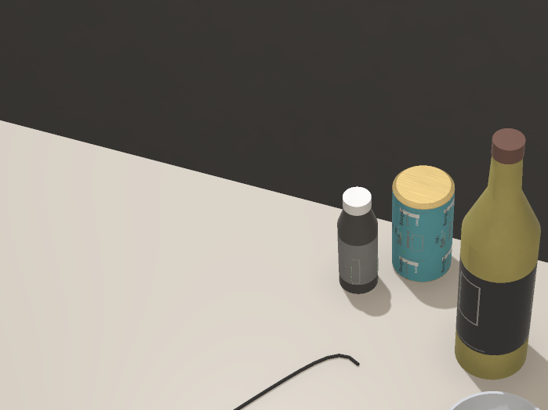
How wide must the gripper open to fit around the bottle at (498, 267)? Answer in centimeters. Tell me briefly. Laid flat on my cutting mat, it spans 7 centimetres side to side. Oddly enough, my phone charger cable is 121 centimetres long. Using the given value, 7 centimetres.
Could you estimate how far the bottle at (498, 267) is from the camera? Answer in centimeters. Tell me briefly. 129 centimetres from the camera.
